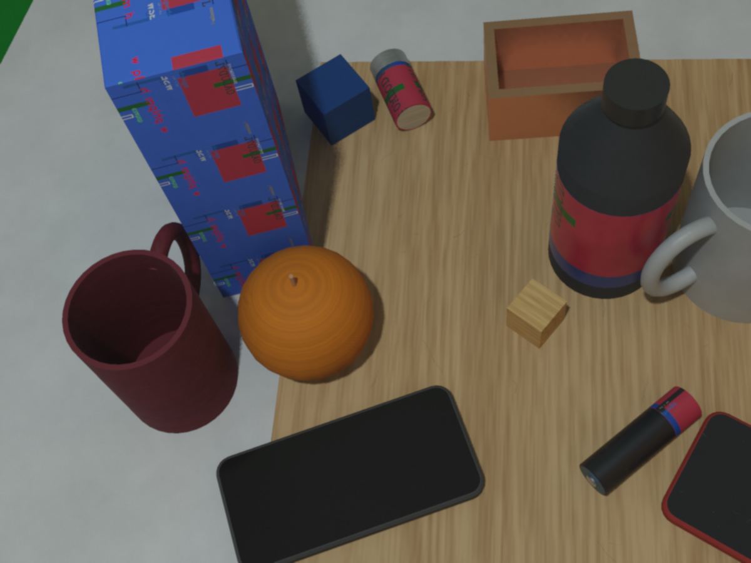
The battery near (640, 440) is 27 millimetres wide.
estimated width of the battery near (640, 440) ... 27 millimetres
